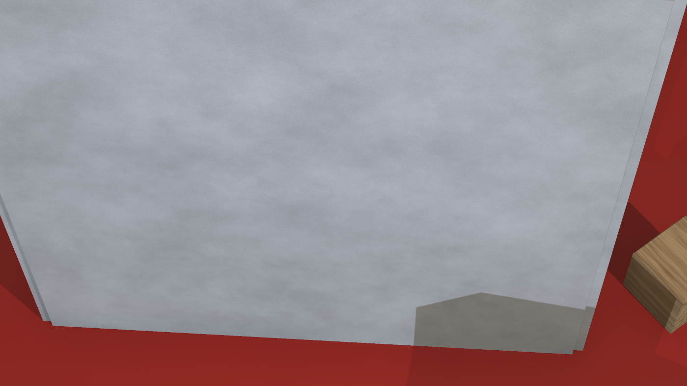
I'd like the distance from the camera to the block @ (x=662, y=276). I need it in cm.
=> 112.5
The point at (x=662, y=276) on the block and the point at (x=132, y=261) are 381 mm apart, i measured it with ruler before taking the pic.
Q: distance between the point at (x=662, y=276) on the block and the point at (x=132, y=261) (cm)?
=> 38.1
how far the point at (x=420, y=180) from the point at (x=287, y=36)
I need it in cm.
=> 16.2
